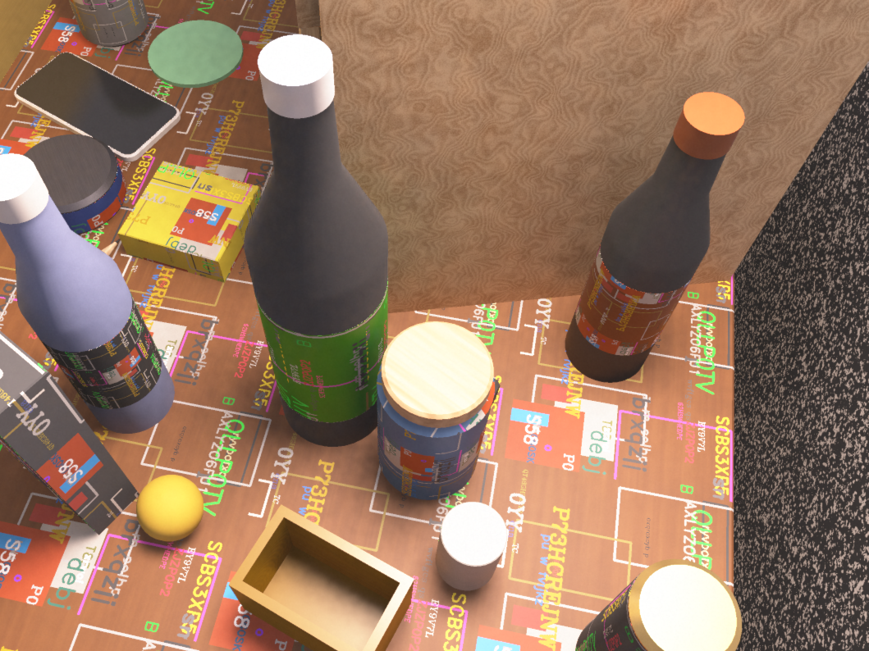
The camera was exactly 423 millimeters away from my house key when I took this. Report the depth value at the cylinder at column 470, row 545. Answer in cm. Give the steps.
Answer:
Real span ≈ 3.7 cm
Edge pixels: (440, 533), (499, 558)
Span in the image = sqrt((499 - 440)^2 + (558 - 533)^2) = 64 px
Focal length ≈ 810 px
Depth = focal length * real span / span in the image = 810 * 3.7 / 64 = 46.8 cm
